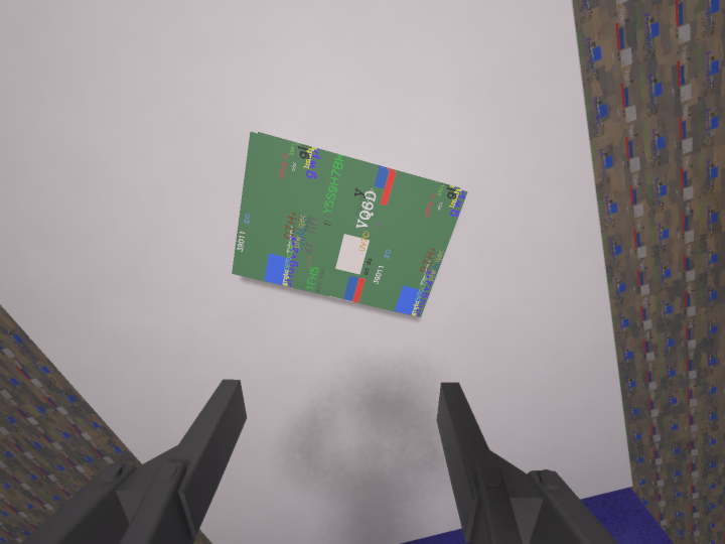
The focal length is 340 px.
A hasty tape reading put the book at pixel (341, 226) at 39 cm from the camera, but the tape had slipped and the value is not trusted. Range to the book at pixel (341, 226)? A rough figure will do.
Depth: 29 cm.
